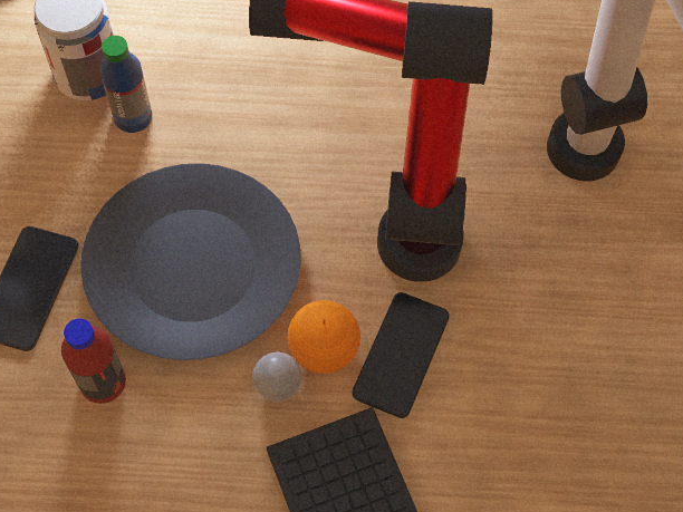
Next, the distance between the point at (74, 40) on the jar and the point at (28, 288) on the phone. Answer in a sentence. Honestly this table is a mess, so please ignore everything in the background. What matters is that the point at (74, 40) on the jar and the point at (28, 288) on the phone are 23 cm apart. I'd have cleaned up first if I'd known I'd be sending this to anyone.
The direct distance between the point at (74, 40) on the jar and the point at (28, 288) on the phone works out to 23 cm.
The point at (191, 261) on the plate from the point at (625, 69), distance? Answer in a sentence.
As the crow flies, the point at (191, 261) on the plate to the point at (625, 69) is 42 cm.
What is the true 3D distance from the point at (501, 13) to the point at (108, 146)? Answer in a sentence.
Between the point at (501, 13) and the point at (108, 146), the distance is 43 cm.
